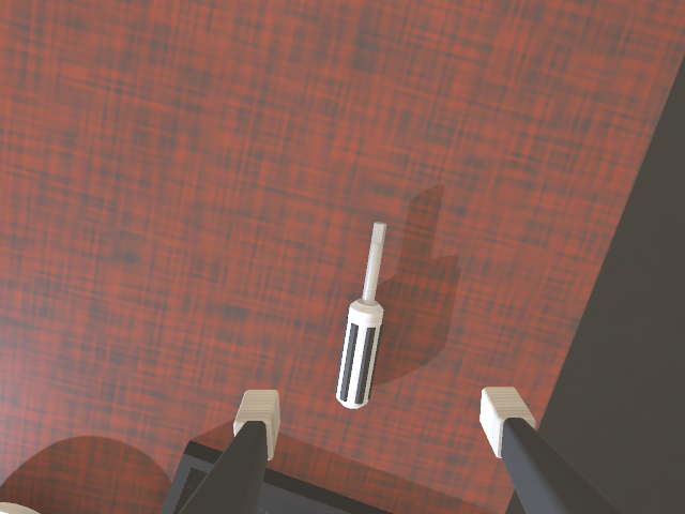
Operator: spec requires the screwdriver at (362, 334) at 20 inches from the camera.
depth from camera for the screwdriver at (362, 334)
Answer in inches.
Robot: 9.4 inches
